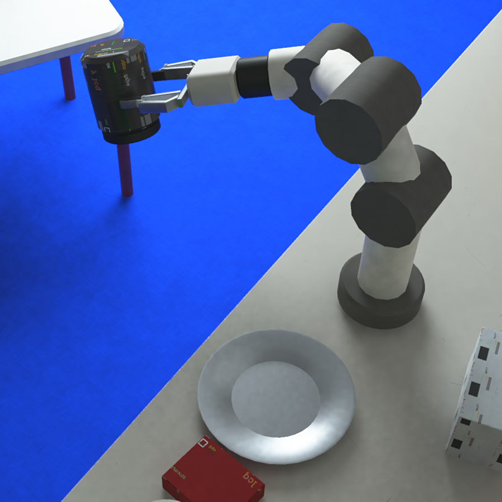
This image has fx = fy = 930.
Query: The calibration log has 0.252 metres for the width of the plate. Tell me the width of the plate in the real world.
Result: 0.252 metres
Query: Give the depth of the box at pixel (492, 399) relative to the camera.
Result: 1.374 metres
